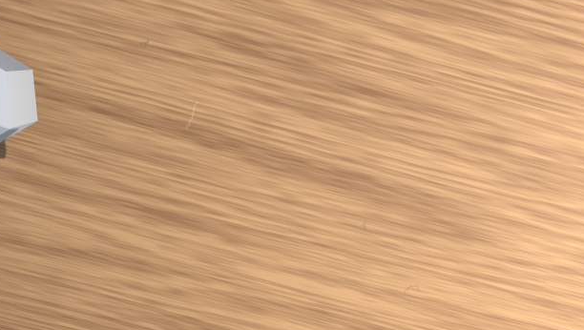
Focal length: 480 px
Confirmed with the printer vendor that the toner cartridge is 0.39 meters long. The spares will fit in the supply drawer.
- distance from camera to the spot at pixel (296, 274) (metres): 0.227
